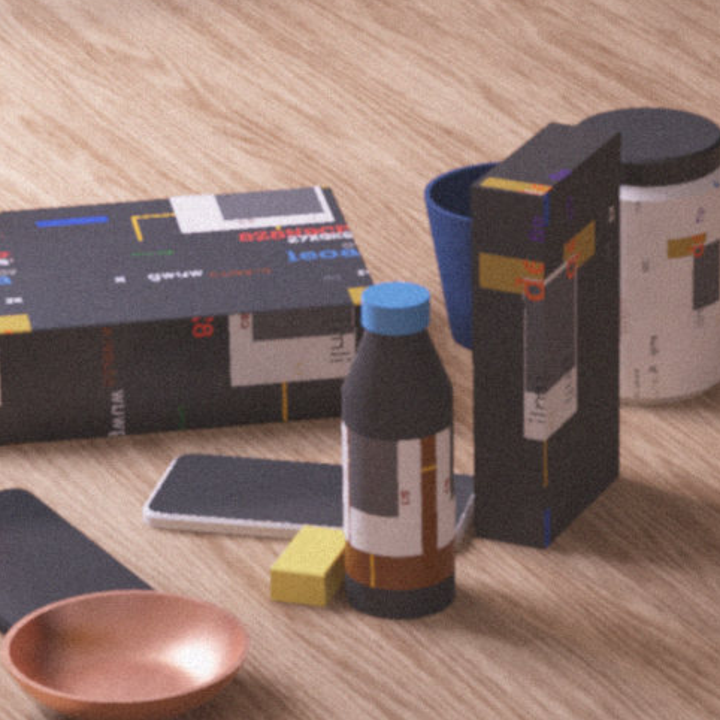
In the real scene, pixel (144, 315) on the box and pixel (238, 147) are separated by 0.4 metres, point to point.
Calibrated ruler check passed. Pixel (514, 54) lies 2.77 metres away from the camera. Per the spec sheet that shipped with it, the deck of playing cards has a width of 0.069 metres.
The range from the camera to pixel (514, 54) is 2.77 metres.
